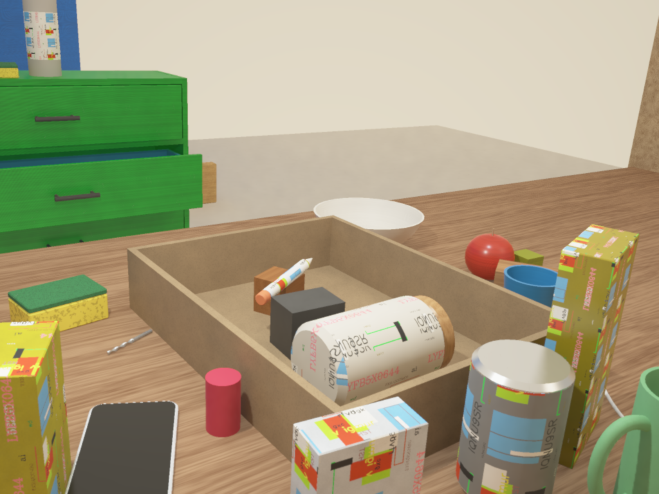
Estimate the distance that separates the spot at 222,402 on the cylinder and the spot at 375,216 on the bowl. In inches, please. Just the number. 24.4
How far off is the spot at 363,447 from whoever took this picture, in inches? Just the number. 16.3
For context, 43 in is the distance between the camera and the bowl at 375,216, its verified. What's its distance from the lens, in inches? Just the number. 43
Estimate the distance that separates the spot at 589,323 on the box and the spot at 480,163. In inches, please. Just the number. 182.1
